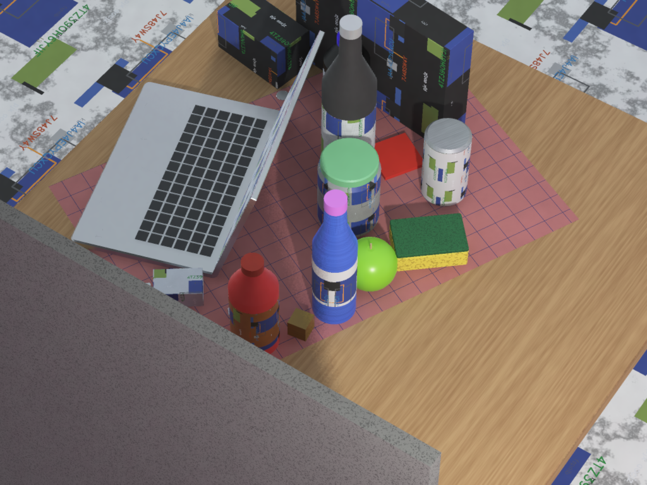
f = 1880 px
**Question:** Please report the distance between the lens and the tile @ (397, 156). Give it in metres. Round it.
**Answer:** Approx. 2.7 m.

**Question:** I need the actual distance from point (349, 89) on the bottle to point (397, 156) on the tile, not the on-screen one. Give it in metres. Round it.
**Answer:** Approx. 0.2 m.

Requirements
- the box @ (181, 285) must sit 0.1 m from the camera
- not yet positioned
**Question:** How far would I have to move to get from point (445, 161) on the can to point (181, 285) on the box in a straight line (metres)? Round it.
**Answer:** Approx. 0.4 m.

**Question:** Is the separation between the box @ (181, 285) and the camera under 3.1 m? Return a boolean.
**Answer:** True

